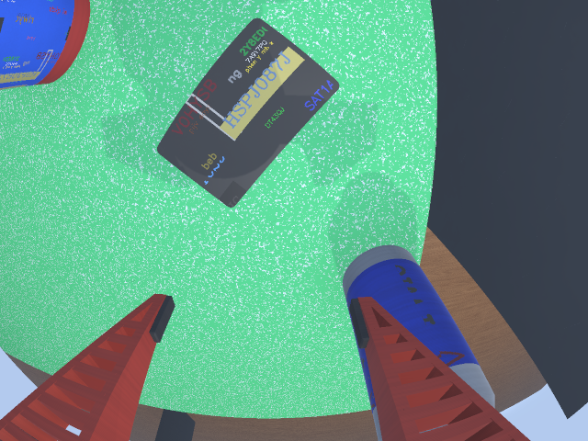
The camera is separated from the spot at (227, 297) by 0.17 meters.
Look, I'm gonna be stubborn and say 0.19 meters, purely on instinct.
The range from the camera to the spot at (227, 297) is 0.17 meters.
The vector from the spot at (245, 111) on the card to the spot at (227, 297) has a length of 0.119 meters.
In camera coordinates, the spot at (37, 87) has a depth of 0.098 meters.
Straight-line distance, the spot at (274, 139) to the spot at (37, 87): 0.17 meters.
